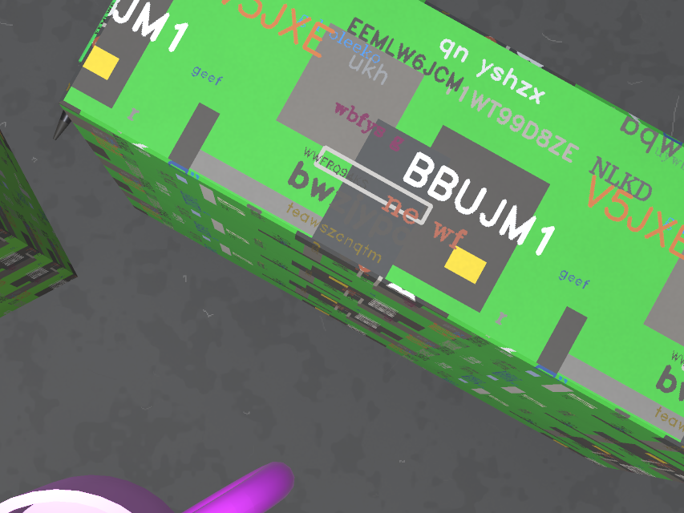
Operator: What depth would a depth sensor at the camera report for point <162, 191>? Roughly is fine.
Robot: 0.51 m.
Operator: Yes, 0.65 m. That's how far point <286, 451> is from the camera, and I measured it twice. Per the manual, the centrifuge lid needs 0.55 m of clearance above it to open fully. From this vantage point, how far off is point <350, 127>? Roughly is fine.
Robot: 0.42 m.
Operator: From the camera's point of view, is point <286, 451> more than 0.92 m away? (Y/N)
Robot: N.
